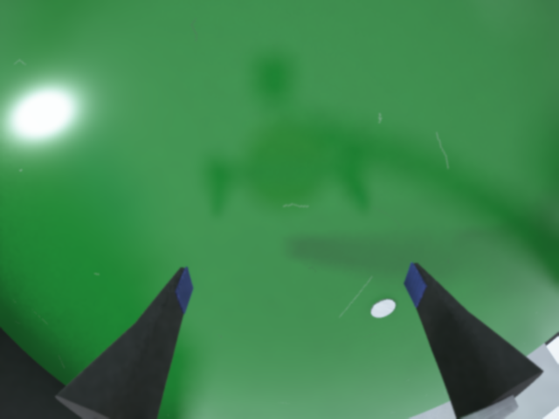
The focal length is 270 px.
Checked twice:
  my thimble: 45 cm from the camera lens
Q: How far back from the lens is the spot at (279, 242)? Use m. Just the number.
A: 0.149
